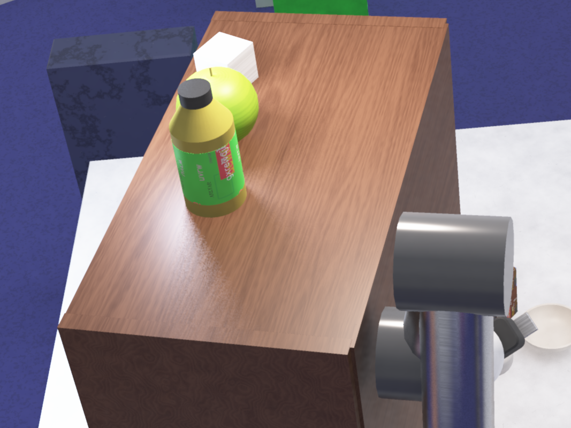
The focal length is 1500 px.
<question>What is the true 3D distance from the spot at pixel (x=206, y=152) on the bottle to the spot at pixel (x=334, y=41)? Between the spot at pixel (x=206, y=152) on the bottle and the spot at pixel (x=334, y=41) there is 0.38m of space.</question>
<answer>0.38m.</answer>
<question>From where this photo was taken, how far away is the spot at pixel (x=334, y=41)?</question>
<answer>Roughly 1.98m.</answer>
